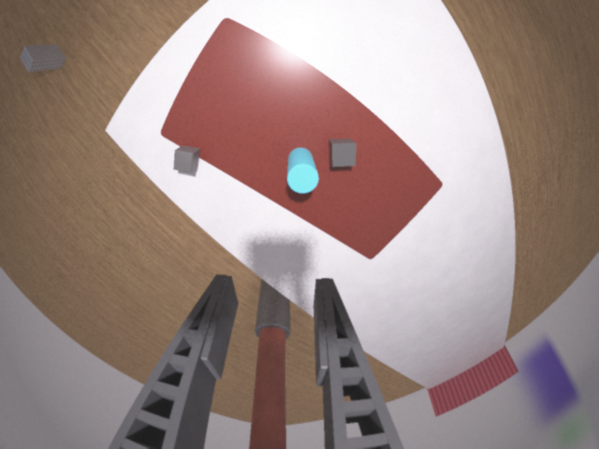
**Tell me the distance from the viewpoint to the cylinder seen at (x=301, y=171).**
255 millimetres

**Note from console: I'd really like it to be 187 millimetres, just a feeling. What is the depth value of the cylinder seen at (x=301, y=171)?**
255 millimetres

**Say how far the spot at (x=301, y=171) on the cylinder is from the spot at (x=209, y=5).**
280 millimetres

